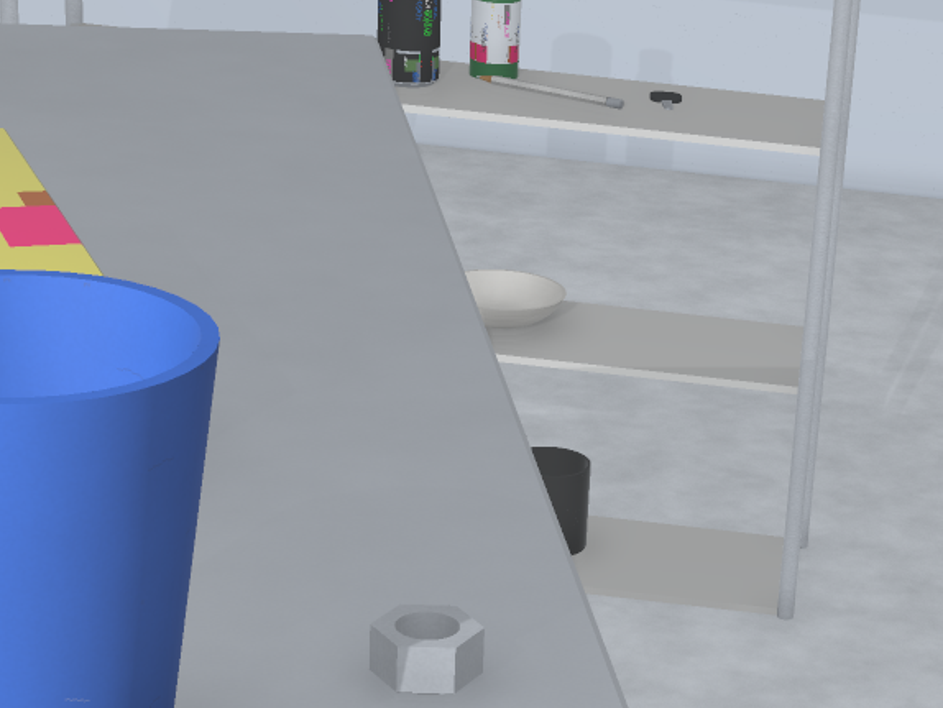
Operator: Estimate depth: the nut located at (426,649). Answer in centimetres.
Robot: 51.2 cm
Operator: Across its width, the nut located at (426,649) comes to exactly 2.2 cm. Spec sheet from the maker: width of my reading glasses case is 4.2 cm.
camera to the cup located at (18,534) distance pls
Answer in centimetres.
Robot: 42.9 cm
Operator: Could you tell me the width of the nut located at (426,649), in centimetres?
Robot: 2.2 cm
